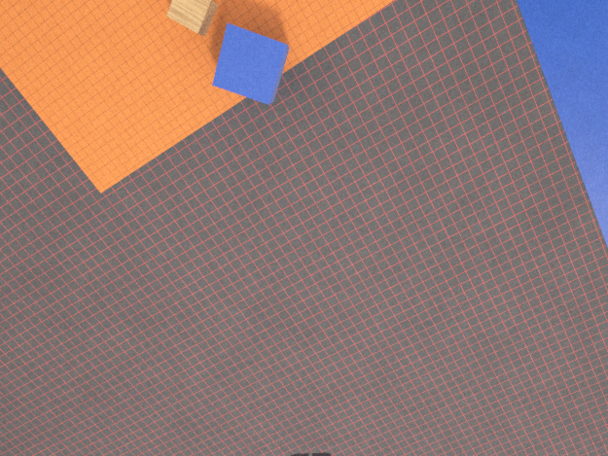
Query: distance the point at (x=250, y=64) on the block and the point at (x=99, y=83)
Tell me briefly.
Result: About 16.1cm, straight-line.
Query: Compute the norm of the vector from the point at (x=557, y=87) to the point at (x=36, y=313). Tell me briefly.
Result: approx 122.7cm
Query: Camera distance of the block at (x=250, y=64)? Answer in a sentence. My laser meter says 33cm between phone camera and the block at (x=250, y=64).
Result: That's 33cm.
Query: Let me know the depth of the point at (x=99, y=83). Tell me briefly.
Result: 38.1cm.
